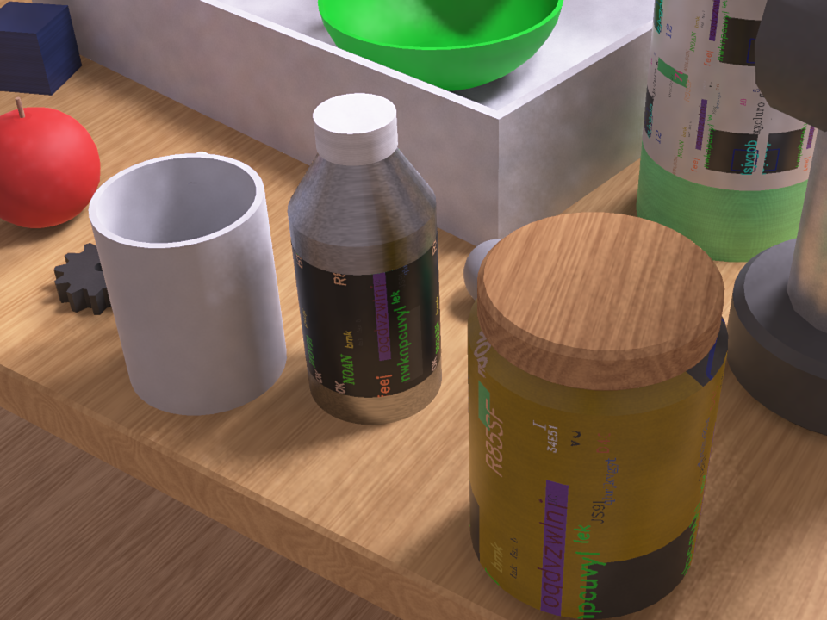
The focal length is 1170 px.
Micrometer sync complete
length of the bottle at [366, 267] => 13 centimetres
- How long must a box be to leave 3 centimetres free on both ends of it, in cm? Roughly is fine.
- 19 centimetres
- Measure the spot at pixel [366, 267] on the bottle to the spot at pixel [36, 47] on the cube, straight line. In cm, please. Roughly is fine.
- 36 centimetres
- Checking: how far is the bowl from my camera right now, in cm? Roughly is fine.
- 73 centimetres
